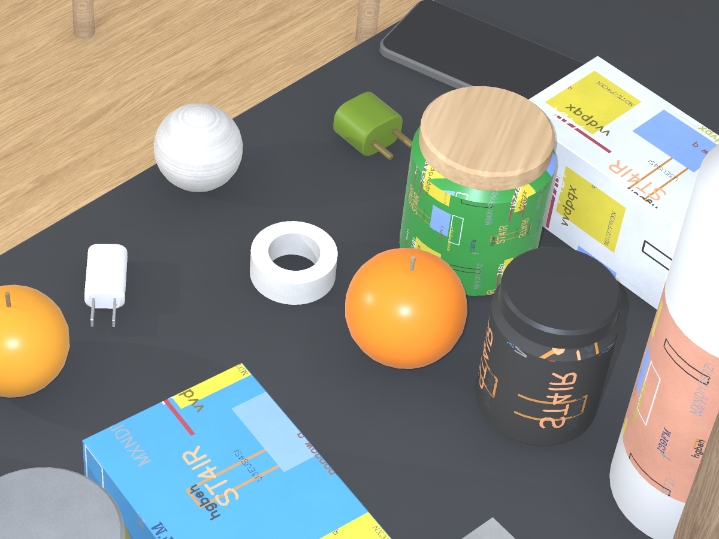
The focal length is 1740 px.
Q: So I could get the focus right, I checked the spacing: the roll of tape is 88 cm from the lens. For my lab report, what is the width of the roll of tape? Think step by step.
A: Depth ≈ 88.0 cm (from the question)
Edge pixels: (250, 259), (336, 266)
Apparent size = √((336 - 250)² + (266 - 259)²) = 86 px
True size = depth · apparent size / focal length = 88.0 · 86 / 1740 = 4.3 cm
